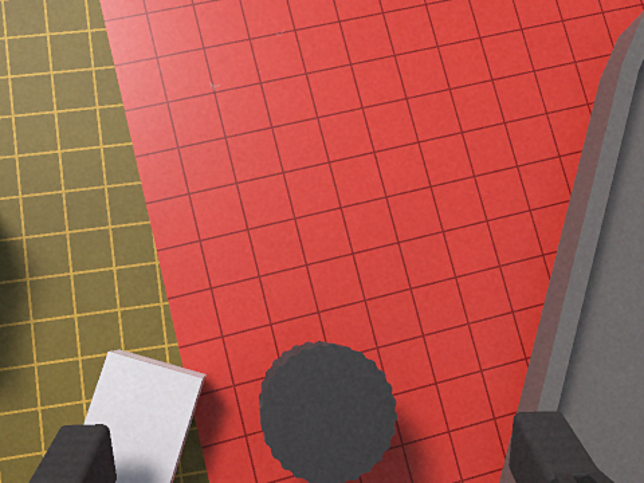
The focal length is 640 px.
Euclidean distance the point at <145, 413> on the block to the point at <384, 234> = 7 cm
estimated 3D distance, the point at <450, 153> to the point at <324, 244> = 4 cm
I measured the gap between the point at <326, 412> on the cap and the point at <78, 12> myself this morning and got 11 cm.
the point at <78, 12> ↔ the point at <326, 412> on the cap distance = 11 cm
